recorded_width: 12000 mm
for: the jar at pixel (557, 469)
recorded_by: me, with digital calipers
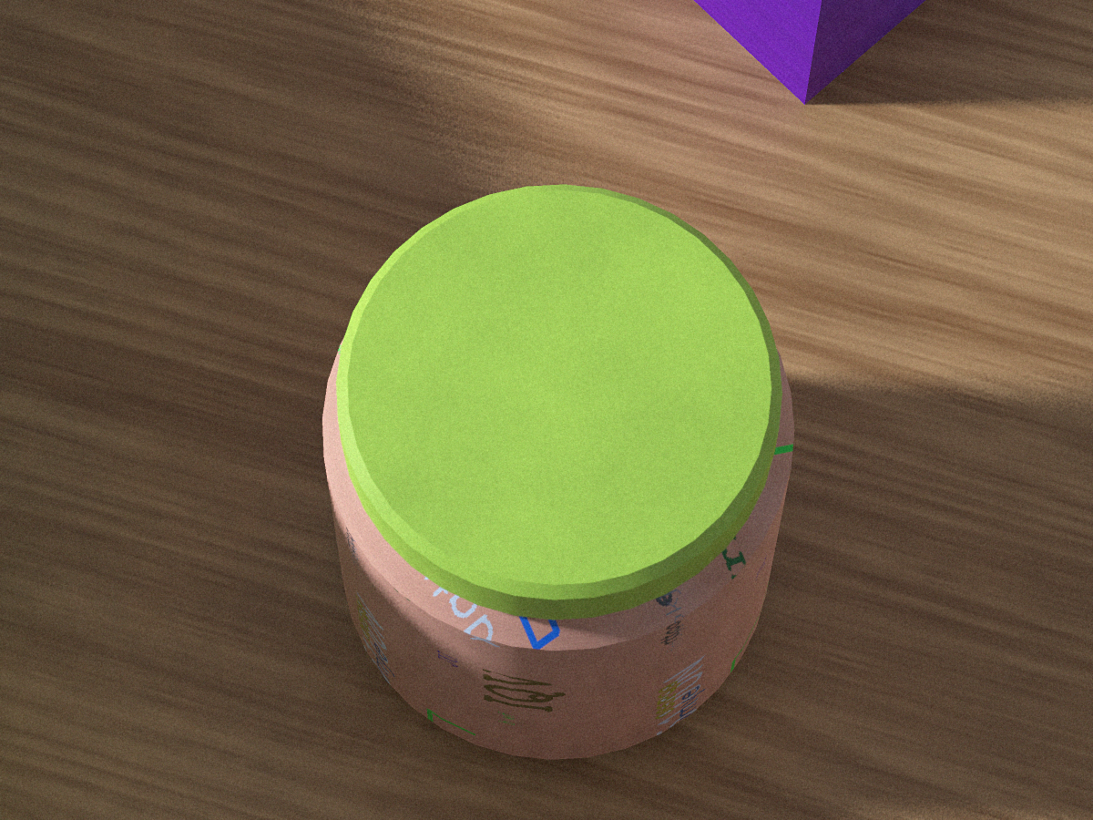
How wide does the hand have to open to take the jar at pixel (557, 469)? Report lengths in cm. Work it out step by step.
12000 mm can't be right, so I'll go by the picture.
Distance from the camera ≈ 63.0 cm
Endpoints: (328, 485), (792, 458)
Size in the image = sqrt((792 - 328)^2 + (485 - 458)^2) = 465 px
Focal length ≈ 3580 px
Actual size = distance from the camera * size in the image / focal length = 63.0 * 465 / 3580 = 8.2 cm
